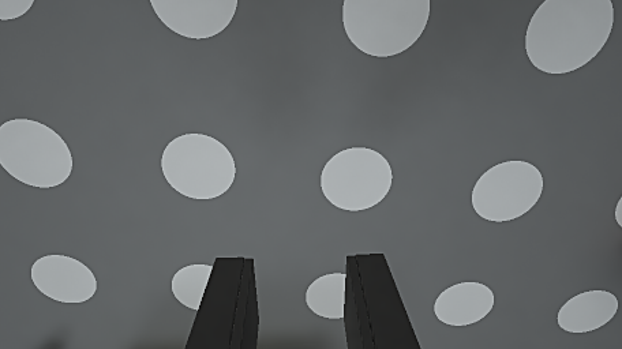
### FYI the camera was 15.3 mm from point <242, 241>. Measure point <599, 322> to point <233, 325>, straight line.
approx. 18.4 centimeters

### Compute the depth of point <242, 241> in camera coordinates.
I think there's been a mix-up: it looks like 15.3 centimeters, not 15.3 mm.

